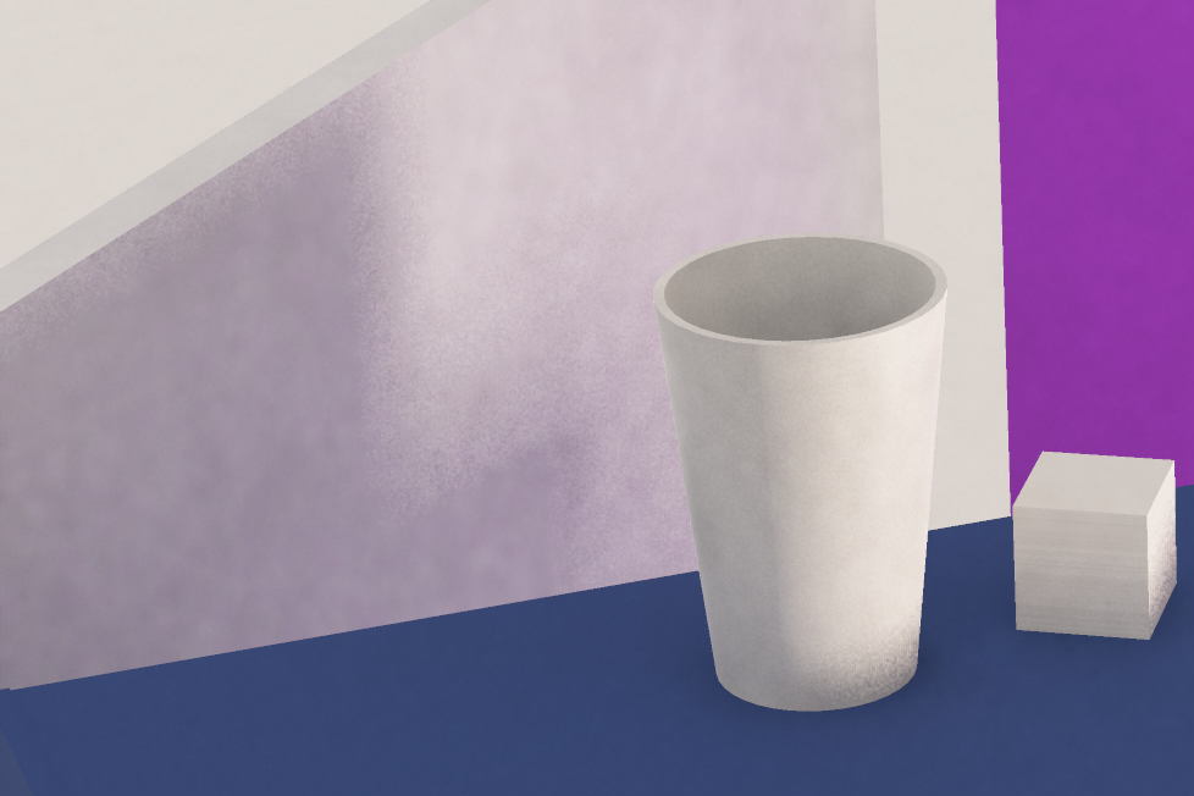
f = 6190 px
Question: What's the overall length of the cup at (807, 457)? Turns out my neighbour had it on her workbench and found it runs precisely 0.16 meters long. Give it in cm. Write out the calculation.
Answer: True size = 16.0 cm (as stated)
No estimate is needed, so the answer is 16.0 cm.
